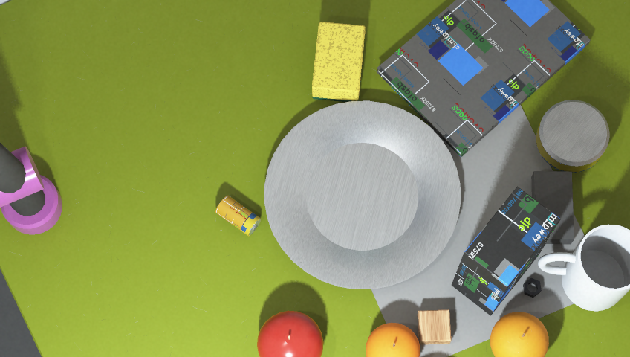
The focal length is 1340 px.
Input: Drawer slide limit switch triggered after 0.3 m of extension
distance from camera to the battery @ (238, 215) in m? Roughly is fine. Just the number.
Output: 1.6
